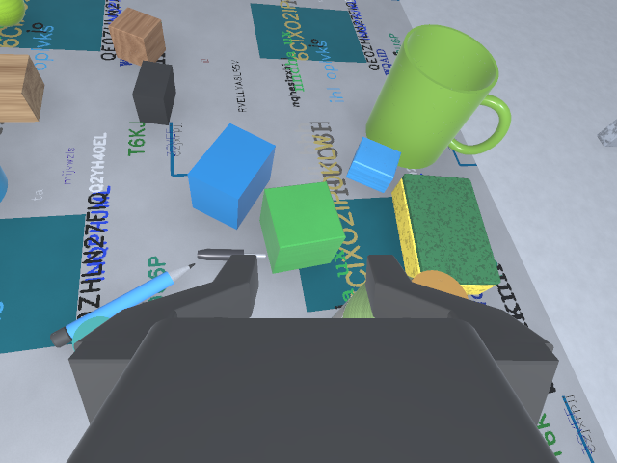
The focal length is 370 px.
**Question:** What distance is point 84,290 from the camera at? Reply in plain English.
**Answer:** Somewhere near 10.6 in.

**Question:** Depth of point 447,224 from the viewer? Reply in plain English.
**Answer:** It's roughly 12.6 in from the lens.

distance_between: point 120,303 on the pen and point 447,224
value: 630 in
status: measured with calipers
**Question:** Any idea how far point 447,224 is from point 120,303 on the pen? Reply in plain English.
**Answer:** That 630 in doesn't fit this picture. I'd estimate 10.4 in.

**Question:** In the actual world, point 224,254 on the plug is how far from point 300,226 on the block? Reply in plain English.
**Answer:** It comes to 2.7 in.

